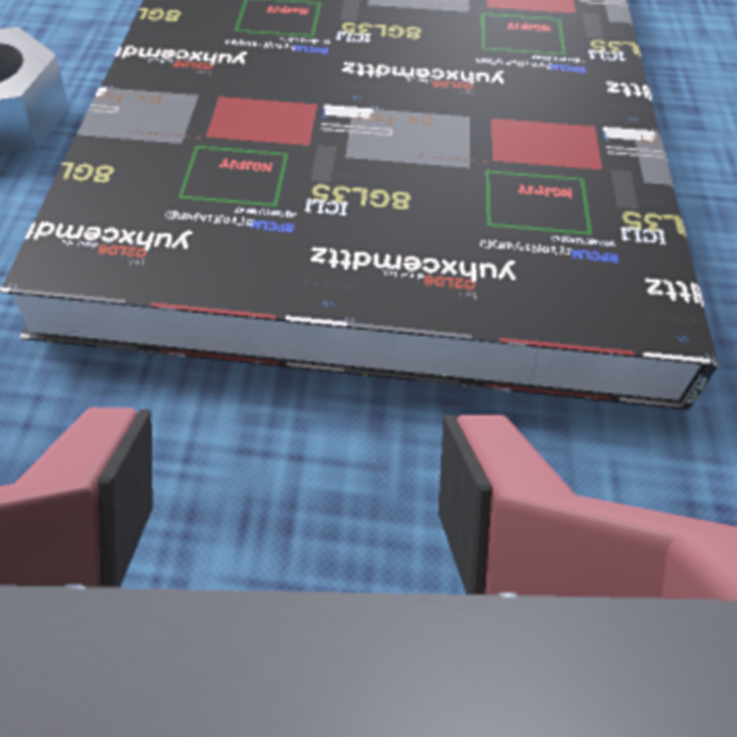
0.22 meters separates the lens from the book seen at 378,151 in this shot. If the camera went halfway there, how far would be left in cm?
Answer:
11 centimetres
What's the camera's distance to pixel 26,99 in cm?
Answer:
22.7 centimetres
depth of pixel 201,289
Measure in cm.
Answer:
18.7 centimetres
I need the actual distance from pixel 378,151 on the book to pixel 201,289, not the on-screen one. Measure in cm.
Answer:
6.8 centimetres
